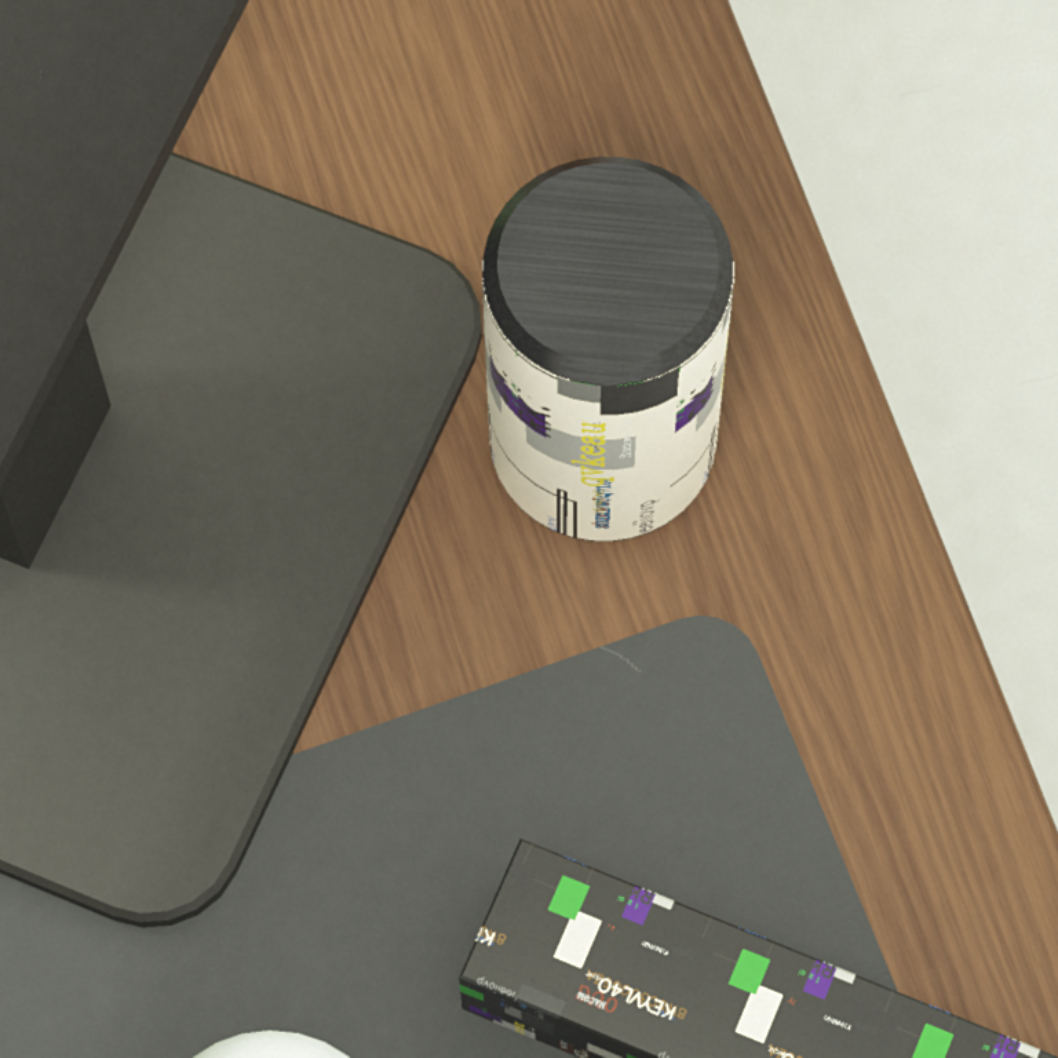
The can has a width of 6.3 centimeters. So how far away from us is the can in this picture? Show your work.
Physical size = 6.3 cm (from the question)
Opposite edges: (485, 349), (725, 349)
Apparent size = 725 − 485 = 240 px
Focal length ≈ 3650 px
Distance from the camera = focal length × physical size / apparent size = 3650 × 6.3 / 240 = 95.8 cm
